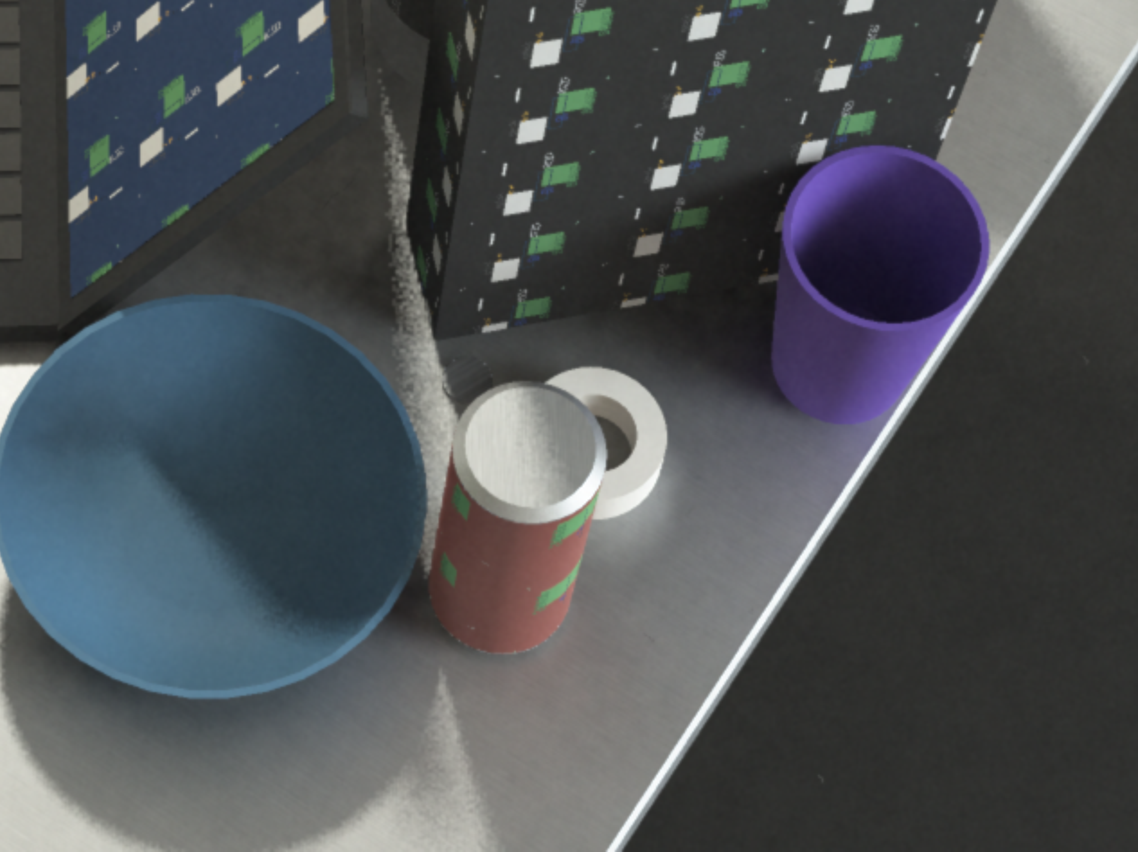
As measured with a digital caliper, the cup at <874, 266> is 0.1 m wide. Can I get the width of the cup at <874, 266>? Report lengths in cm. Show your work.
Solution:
Physical size = 10.0 cm (given)
No estimate is needed, so the answer is 10.0 cm.
